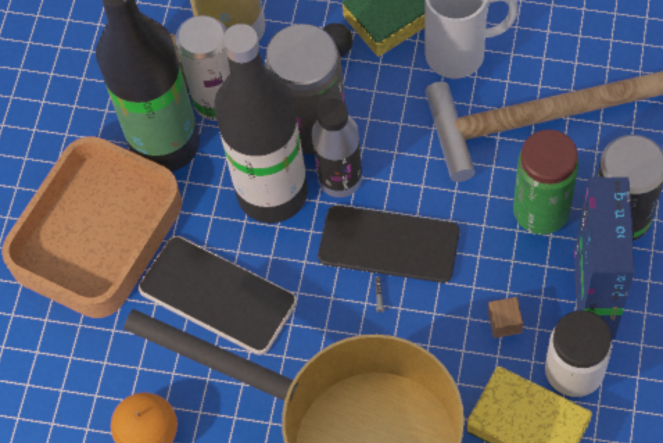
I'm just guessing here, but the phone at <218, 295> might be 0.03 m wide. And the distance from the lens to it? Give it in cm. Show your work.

Physical size ≈ 7.3 cm
Edge pixels: (202, 325), (233, 263)
Apparent size = √((233 − 202)² + (325 − 263)²) = 69 px
Focal length ≈ 1540 px
Distance from the camera = focal length × physical size / apparent size = 1540 × 7.3 / 69 = 162.9 cm
